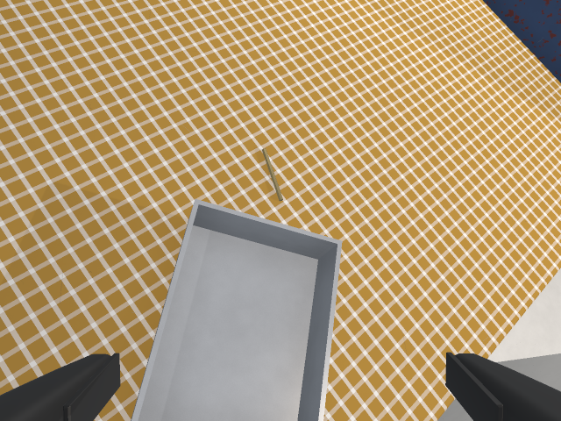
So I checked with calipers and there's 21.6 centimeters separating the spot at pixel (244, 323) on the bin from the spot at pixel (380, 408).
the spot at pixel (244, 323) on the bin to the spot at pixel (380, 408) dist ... 21.6 centimeters
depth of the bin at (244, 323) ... 57.2 centimeters
